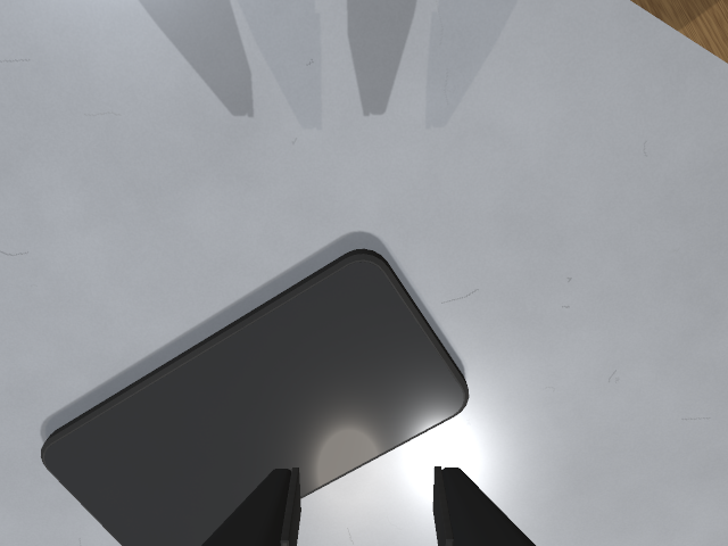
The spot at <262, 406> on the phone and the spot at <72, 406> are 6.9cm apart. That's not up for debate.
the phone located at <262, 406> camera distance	23.1cm.
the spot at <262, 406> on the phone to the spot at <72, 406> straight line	6.9cm.
